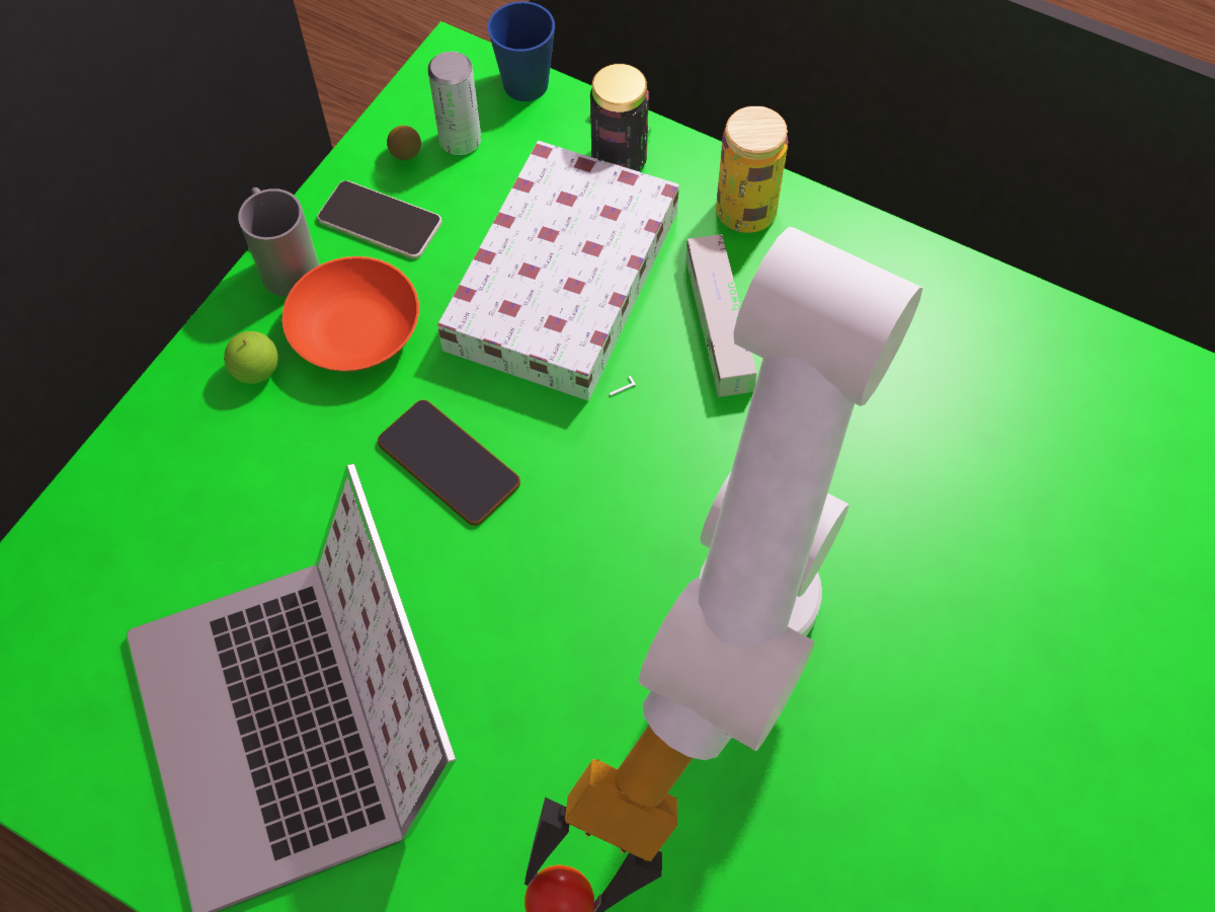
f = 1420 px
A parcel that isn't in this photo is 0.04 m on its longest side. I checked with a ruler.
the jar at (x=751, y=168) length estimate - 0.16 m.
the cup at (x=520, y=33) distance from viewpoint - 1.81 m.
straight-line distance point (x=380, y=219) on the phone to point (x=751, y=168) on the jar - 0.46 m.
